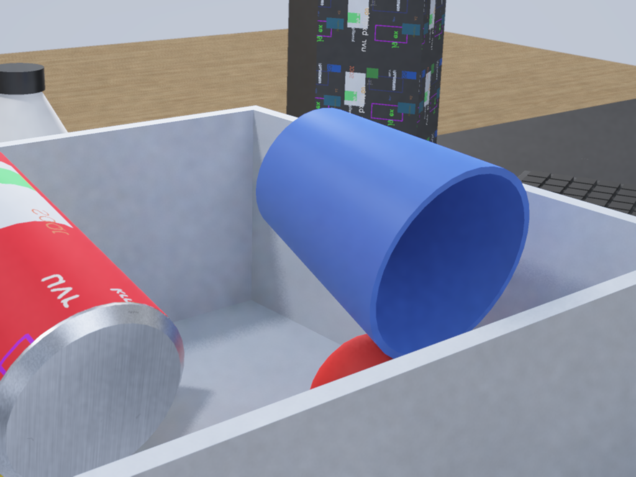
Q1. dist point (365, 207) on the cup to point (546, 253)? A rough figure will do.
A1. ~11 centimeters

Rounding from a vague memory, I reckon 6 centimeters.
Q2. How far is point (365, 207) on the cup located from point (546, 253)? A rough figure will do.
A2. ~11 centimeters

